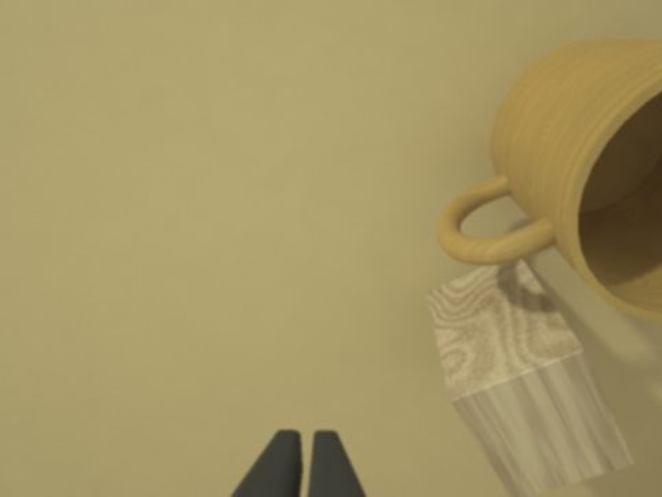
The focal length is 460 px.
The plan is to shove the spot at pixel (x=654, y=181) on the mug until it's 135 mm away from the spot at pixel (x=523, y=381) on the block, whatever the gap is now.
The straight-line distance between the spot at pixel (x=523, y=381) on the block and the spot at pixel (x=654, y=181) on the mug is 118 mm.
